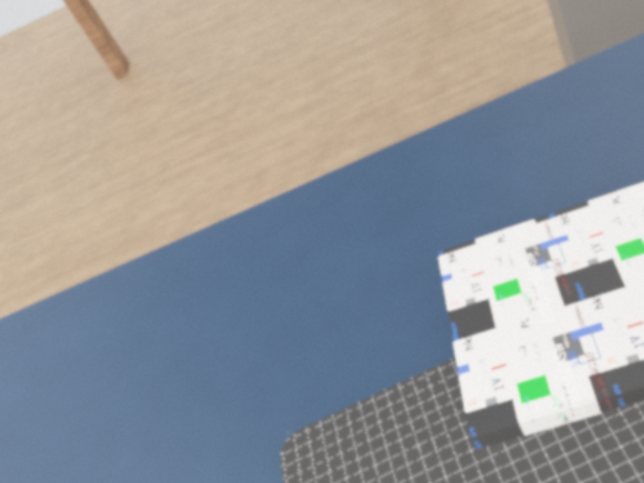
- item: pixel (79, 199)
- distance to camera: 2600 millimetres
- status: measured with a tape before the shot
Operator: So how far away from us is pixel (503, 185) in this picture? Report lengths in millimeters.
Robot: 538 mm.
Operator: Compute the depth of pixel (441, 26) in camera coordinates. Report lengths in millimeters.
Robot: 2436 mm.
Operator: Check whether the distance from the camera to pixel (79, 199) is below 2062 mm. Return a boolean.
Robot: False
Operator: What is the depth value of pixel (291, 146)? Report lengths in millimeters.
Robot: 2272 mm.
